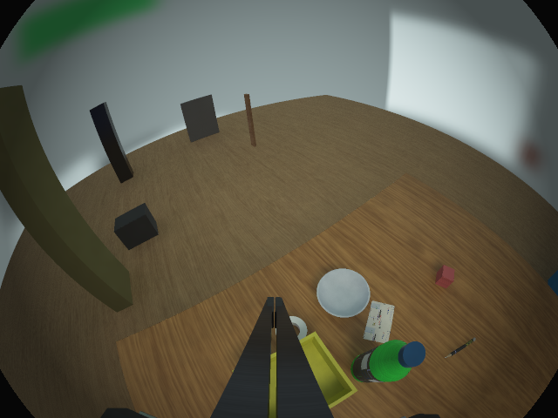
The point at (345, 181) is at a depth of 182.3 cm.
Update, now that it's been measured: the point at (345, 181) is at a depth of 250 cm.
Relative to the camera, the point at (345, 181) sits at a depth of 250 cm.
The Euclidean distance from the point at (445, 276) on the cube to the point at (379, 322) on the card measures 26.3 cm.
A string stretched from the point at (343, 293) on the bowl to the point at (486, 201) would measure 347.3 cm.
